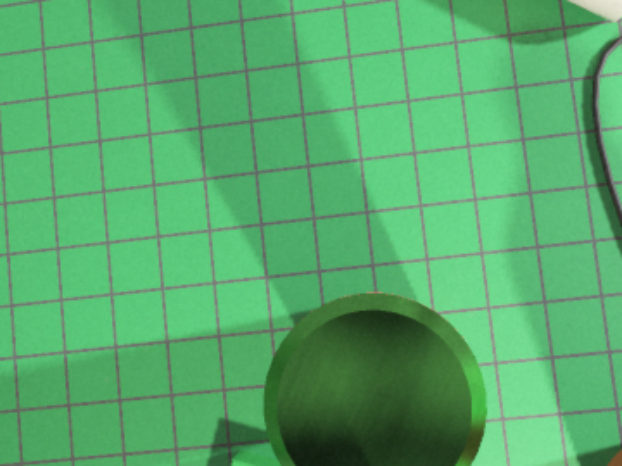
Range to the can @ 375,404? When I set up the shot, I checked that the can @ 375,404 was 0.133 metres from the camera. 0.133 metres
